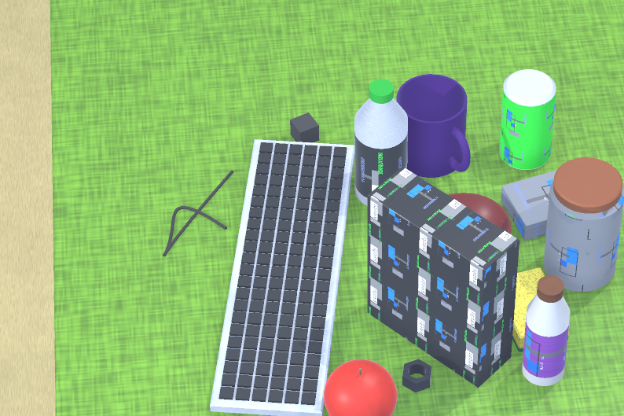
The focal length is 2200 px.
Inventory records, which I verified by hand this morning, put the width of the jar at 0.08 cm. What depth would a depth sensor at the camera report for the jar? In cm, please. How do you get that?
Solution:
0.08 cm can't be right, so I'll go by the picture.
True size ≈ 8.5 cm
Endpoints: (547, 220), (619, 228)
Size in the image = √((619 − 547)² + (228 − 220)²) = 72 px
Depth = focal length × true size / size in the image = 2200 × 8.5 / 72 = 259.7 cm
